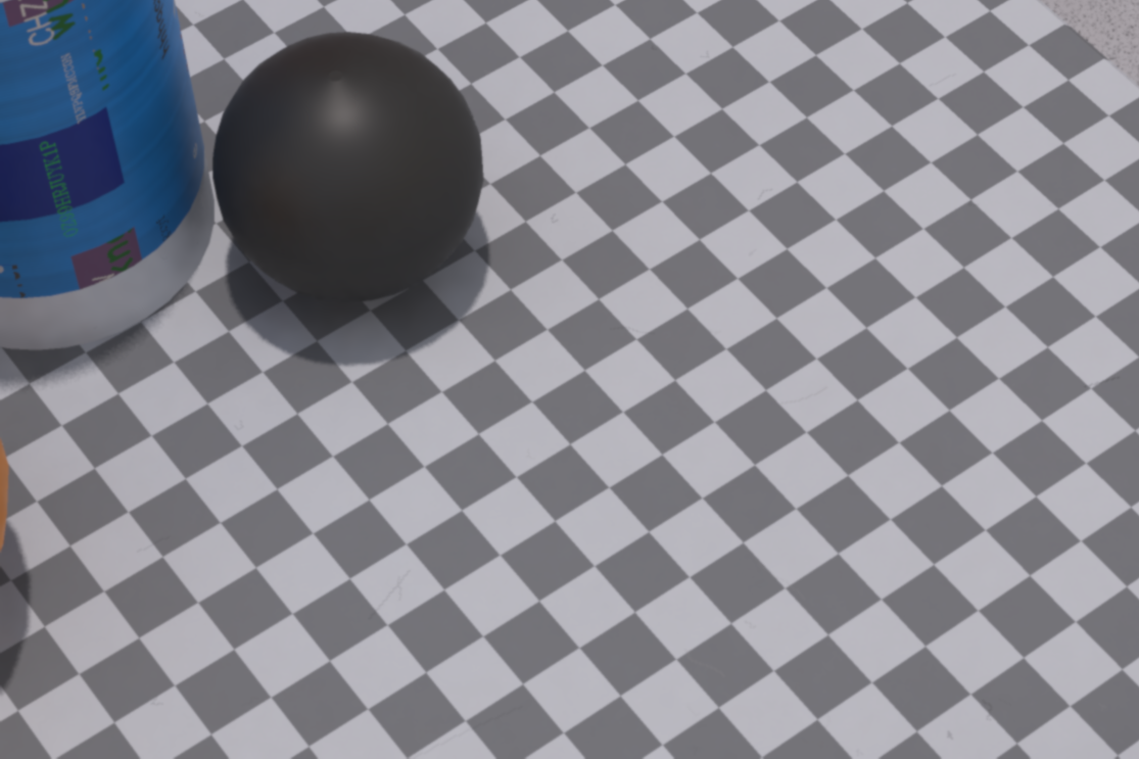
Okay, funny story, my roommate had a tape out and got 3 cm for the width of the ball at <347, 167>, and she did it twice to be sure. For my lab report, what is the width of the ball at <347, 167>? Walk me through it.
Actual span = 3.0 cm (your figure)
Answer: 3.0 cm
